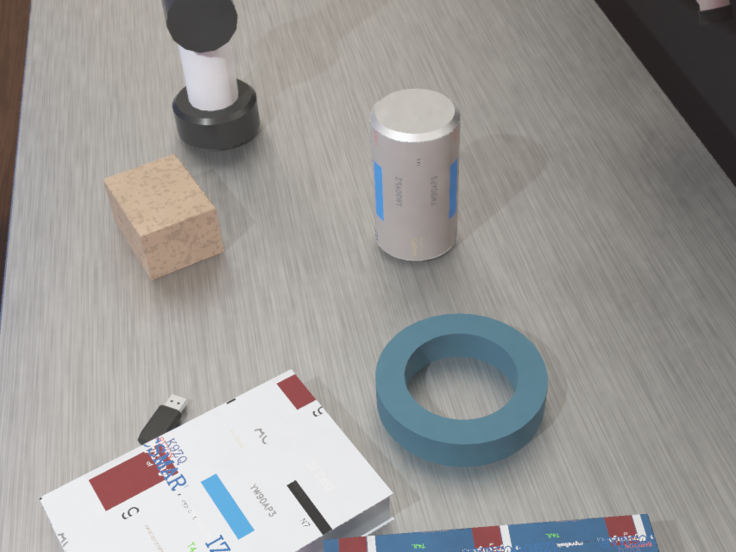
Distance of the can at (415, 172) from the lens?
Along the camera's viewing axis, the can at (415, 172) is 72.6 centimeters out.

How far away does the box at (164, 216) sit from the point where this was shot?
The distance from the camera to the box at (164, 216) is 77.1 centimeters.

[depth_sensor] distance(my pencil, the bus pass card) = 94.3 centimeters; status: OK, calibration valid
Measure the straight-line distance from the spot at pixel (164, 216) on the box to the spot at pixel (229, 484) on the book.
The 3D distance between the spot at pixel (164, 216) on the box and the spot at pixel (229, 484) on the book comes to 24.6 centimeters.

